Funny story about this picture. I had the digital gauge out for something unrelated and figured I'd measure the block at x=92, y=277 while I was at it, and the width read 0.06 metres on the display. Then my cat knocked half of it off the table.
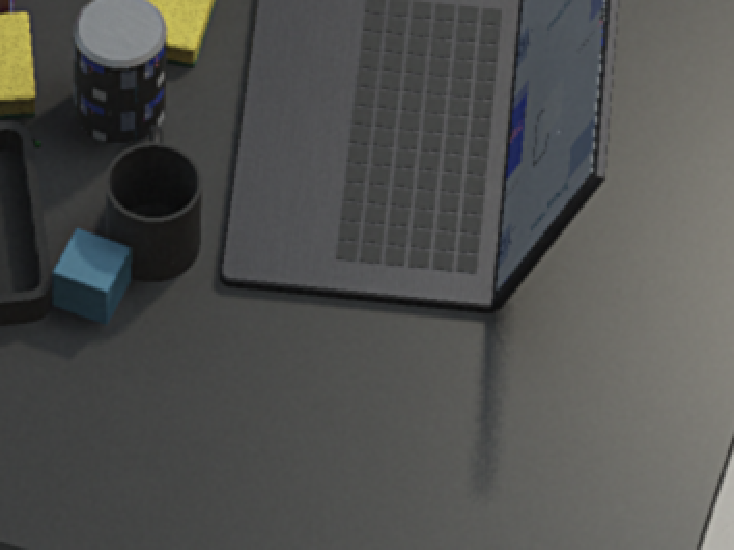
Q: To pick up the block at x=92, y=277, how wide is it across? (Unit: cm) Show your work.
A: Real size = 6.0 cm (given)
There's nothing to calculate: the width is 6.0 cm.
